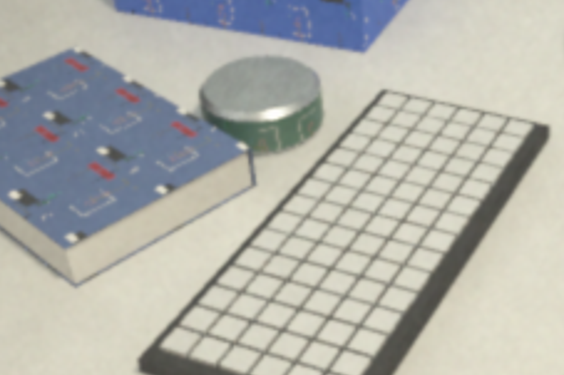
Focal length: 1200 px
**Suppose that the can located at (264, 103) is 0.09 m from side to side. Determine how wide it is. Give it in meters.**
0.09

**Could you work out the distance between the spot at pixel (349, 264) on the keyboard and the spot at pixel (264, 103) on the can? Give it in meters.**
0.18

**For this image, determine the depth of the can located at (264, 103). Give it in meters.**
0.9

